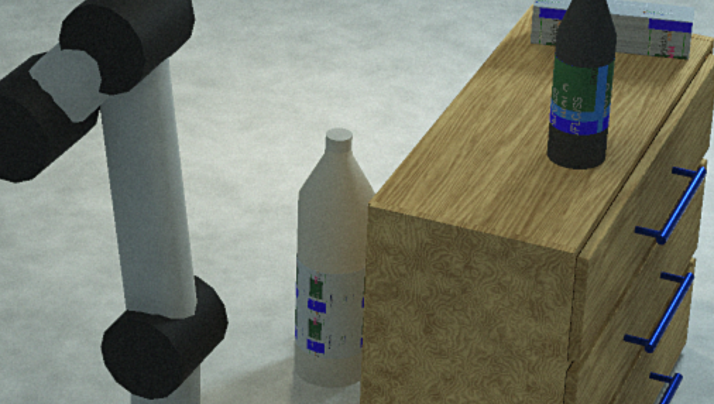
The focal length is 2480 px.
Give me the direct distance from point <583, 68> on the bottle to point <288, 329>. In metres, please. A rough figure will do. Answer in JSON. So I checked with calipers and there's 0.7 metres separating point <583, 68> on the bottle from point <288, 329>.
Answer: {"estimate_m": 0.7}
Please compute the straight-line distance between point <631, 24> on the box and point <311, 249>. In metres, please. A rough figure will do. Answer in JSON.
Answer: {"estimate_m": 0.5}
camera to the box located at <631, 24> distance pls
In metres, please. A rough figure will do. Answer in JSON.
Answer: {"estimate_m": 2.8}
